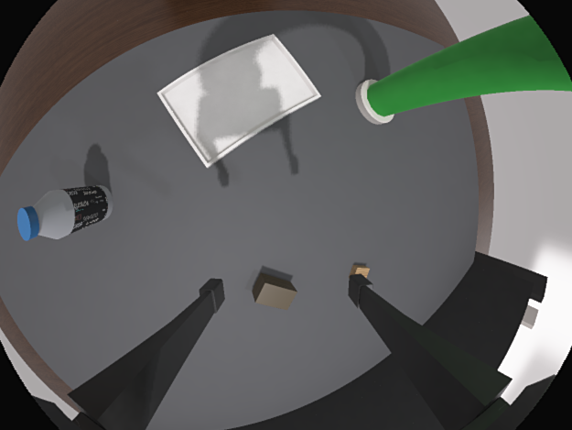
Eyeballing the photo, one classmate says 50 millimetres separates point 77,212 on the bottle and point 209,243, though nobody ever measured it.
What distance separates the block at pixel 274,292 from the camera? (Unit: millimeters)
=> About 275 mm.
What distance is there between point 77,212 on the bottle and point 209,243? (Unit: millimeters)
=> About 189 mm.
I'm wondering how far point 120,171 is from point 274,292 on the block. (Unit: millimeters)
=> About 292 mm.
